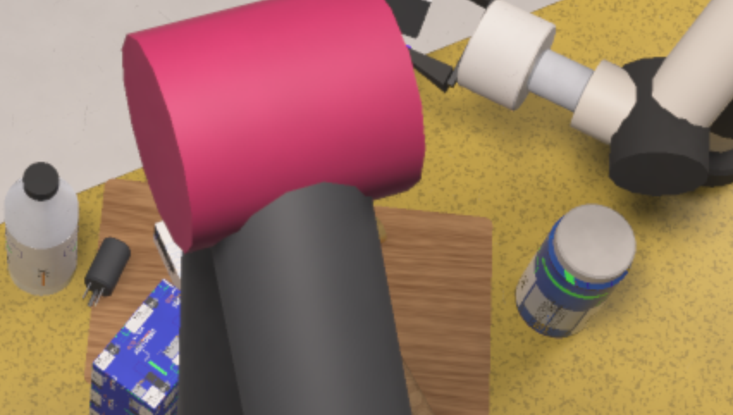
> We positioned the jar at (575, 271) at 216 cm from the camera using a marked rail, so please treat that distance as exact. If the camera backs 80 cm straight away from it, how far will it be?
296 cm
